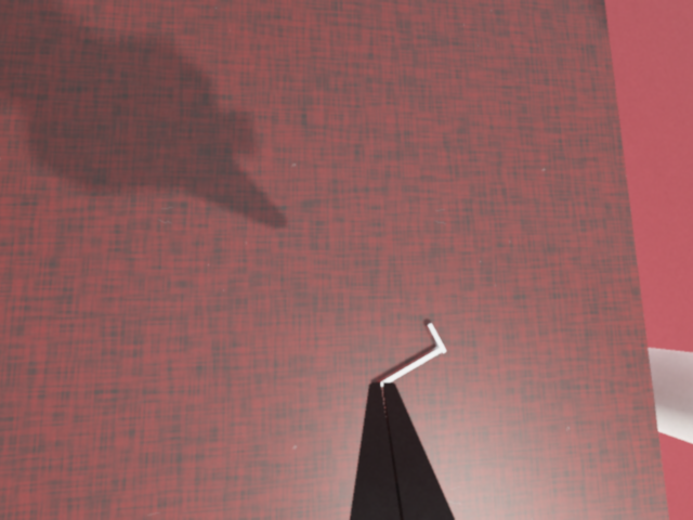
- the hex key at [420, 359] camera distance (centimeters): 26.1
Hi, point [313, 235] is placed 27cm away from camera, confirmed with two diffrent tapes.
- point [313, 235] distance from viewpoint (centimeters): 27
